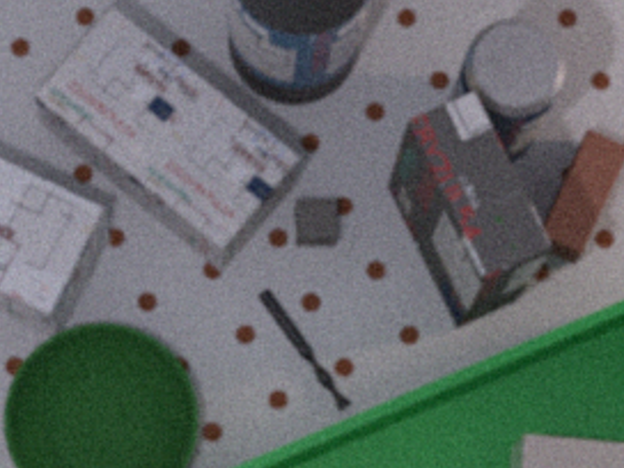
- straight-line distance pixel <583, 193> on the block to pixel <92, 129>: 0.28 m
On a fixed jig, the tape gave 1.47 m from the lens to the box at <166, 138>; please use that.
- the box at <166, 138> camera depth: 1.47 m
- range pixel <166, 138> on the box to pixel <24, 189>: 0.08 m
